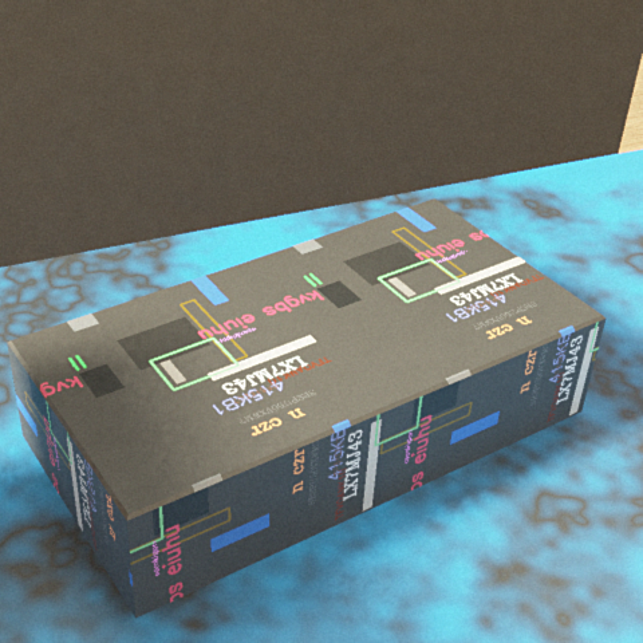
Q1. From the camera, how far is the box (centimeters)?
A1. 24.5 centimetres

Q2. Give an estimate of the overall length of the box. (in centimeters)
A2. 13.6 centimetres

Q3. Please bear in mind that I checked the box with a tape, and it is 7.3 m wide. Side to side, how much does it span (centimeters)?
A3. I think there's been a mix-up: it looks like 7.3 centimetres, not 7.3 m.

